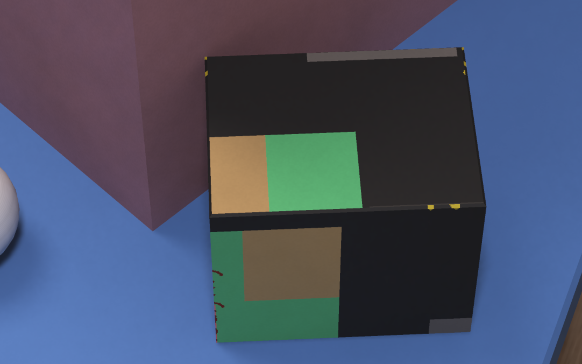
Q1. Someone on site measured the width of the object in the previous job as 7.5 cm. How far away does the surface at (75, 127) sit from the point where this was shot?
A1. 64.9 cm.

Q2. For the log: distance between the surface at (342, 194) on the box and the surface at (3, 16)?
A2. 14.1 cm.

